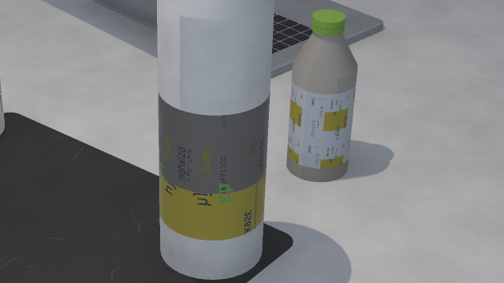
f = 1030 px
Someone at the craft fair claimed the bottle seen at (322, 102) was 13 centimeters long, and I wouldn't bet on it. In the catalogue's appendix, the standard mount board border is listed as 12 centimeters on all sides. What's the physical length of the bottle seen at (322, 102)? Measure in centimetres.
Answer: About 16.5 centimetres
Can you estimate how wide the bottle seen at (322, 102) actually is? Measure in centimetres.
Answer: About 5.8 centimetres
